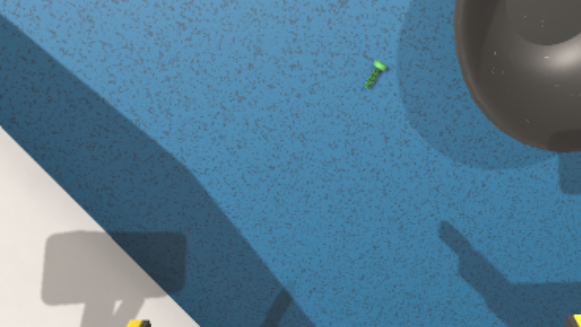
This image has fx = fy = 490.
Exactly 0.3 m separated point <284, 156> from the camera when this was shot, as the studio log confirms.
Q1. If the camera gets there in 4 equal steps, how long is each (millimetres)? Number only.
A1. 75

